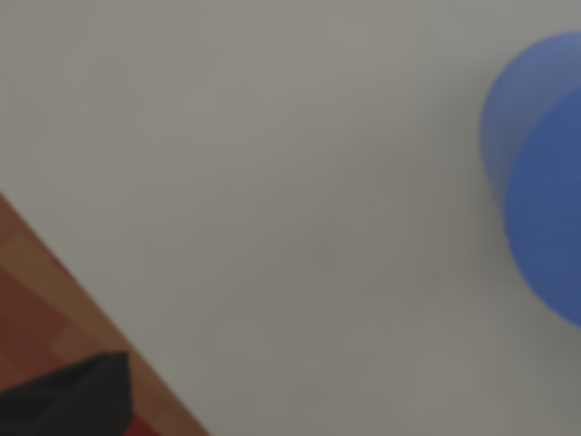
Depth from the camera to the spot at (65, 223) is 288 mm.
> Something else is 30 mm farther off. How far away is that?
318 mm.
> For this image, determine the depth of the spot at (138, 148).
277 mm.
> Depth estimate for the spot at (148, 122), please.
274 mm.
